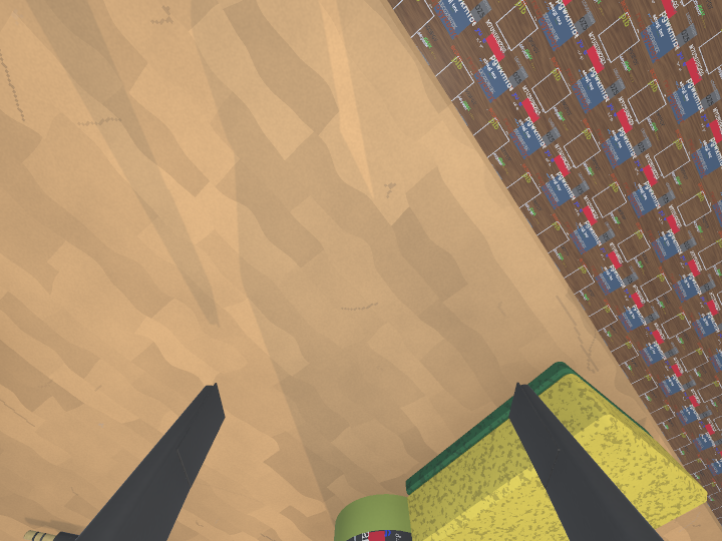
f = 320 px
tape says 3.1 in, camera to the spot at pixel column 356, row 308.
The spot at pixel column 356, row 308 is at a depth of 3.1 in.
